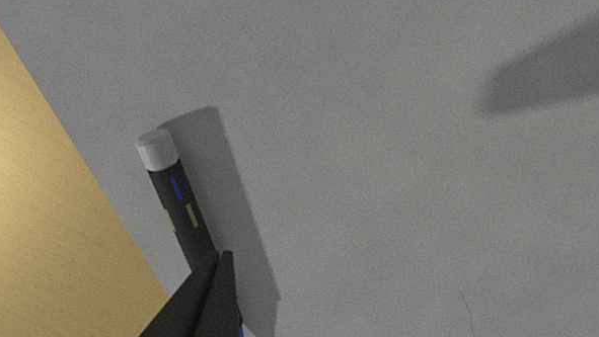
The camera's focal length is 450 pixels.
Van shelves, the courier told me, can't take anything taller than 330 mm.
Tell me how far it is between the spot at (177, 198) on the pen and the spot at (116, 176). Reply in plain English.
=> approx 24 mm
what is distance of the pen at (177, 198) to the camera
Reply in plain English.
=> Roughly 135 mm from the viewpoint.
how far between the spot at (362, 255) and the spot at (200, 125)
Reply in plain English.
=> approx 69 mm
